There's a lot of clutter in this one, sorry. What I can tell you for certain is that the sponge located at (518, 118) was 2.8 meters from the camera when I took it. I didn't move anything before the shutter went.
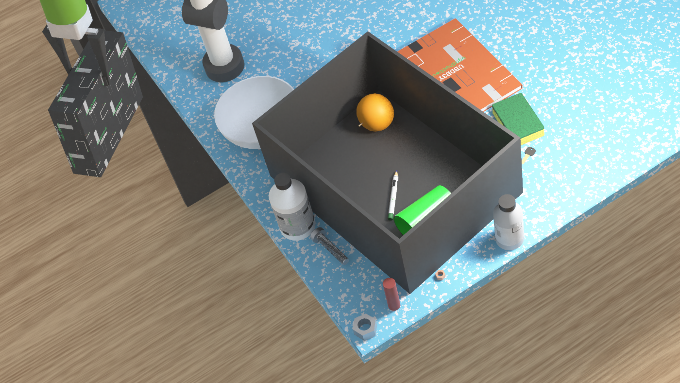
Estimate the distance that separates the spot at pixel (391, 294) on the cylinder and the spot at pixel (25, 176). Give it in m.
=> about 2.24 meters
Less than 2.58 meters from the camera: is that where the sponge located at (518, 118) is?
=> no
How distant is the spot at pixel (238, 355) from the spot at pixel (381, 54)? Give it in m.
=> about 1.36 meters
